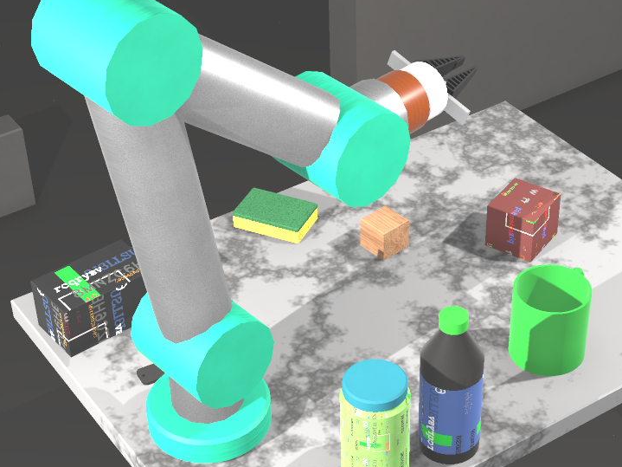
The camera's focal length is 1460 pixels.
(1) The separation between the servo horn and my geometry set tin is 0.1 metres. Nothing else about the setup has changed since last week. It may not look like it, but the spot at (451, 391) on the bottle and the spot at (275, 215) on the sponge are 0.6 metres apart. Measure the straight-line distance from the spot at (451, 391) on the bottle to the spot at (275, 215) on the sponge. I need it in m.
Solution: According to the information above, 0.6 metres.
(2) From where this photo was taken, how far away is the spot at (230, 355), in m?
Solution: 1.9 metres from the camera.
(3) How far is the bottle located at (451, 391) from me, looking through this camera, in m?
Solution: 1.9 metres.
